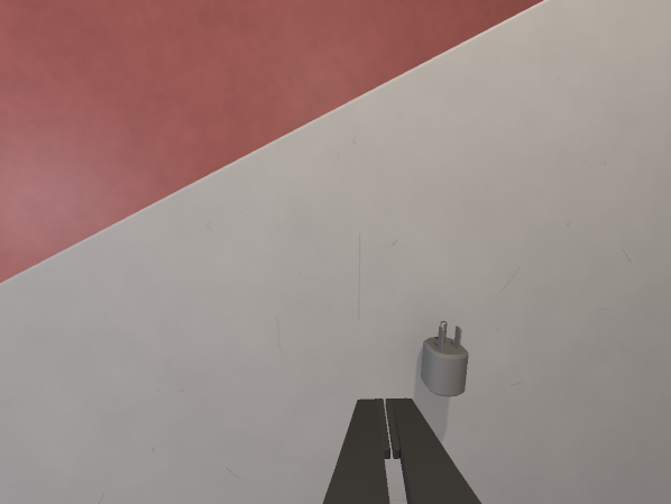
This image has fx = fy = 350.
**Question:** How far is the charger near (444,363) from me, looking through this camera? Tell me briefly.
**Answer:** Estimated at 236 millimeters.

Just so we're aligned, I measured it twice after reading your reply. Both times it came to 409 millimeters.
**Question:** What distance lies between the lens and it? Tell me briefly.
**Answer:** 409 millimeters from the camera.

